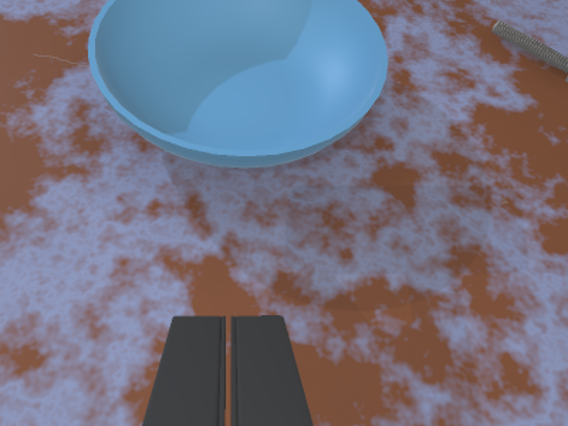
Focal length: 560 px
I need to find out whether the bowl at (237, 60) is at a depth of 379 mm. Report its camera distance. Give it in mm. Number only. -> 293
